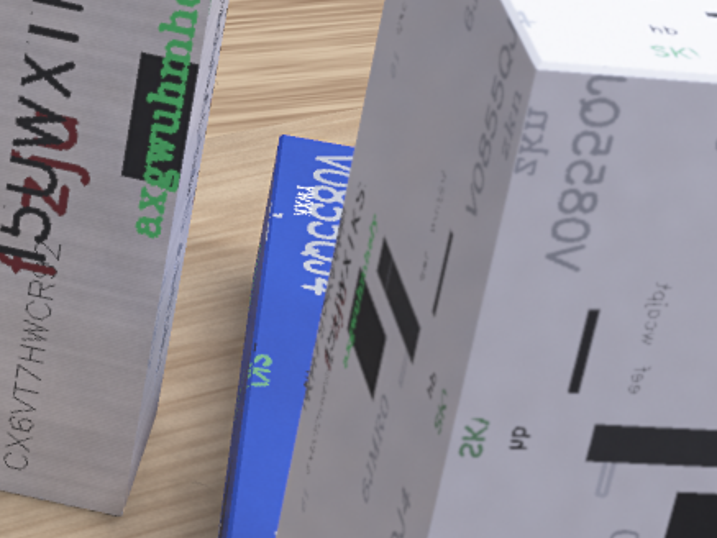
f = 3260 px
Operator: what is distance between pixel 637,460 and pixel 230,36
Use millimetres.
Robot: 417 mm
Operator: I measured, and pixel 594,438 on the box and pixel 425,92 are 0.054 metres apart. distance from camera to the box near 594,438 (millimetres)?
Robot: 430 mm
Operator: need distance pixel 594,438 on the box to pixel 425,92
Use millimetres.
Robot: 54 mm
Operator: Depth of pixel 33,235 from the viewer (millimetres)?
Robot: 610 mm
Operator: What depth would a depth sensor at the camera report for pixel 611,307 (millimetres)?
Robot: 419 mm
